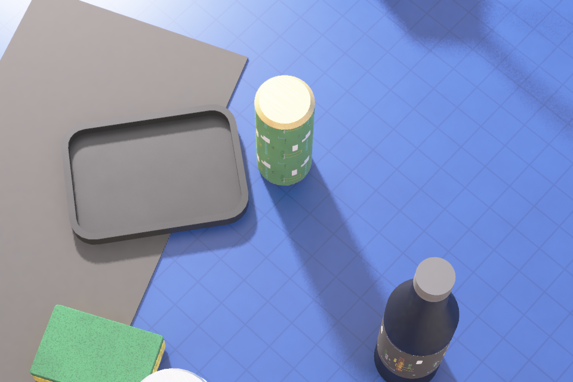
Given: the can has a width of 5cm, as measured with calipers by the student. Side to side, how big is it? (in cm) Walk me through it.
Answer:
True span = 5.0 cm (your figure)
Answer: 5.0 cm
